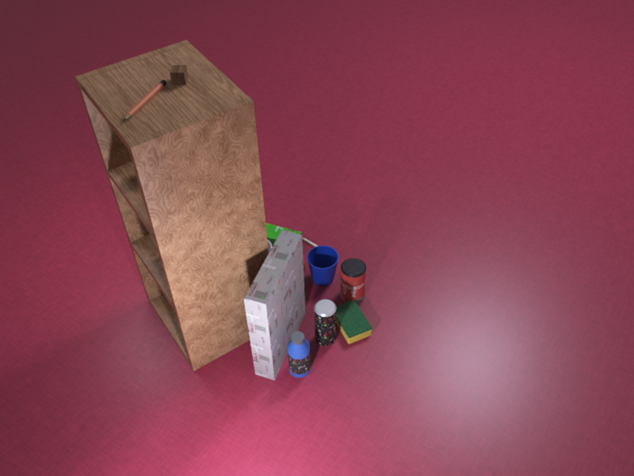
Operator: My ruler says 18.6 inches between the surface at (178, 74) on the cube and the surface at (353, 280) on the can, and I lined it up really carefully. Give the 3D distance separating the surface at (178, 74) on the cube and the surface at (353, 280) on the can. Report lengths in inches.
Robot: The answer is 18.6 inches.
